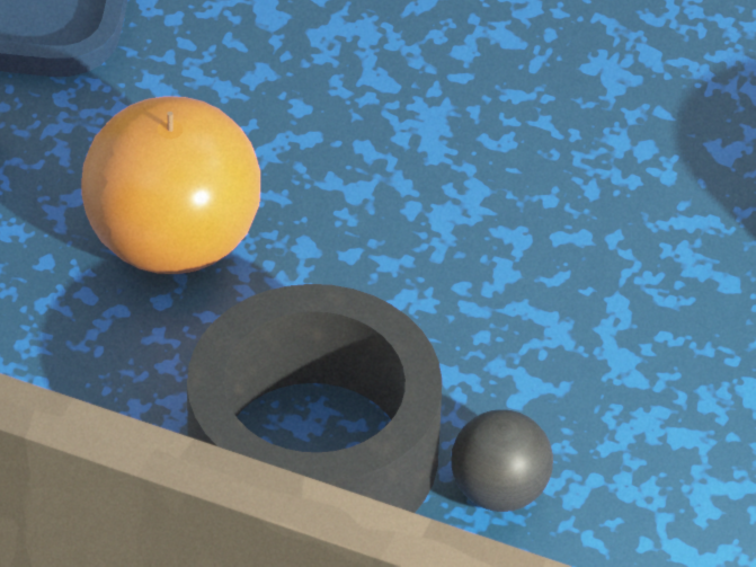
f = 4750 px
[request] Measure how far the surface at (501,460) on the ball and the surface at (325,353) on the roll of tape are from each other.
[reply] Roughly 0.1 m.
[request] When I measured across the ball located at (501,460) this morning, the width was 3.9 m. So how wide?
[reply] It looks closer to 0.04 m, so I'd double-check that 3.9 m.
